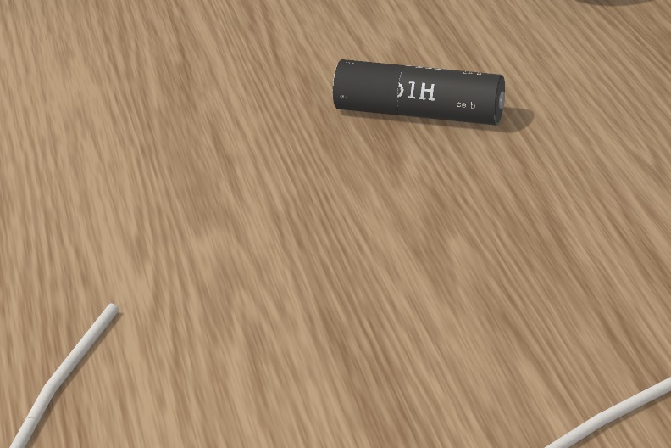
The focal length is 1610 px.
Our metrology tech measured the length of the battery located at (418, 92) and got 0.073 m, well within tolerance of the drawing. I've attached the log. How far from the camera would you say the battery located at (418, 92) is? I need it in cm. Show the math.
Actual size = 7.3 cm (given)
Edges: (333, 83), (504, 100)
Size in pixels = √((504 - 333)² + (100 - 83)²) = 172 px
Distance = focal length · actual size / size in pixels = 1610 · 7.3 / 172 = 68.3 cm
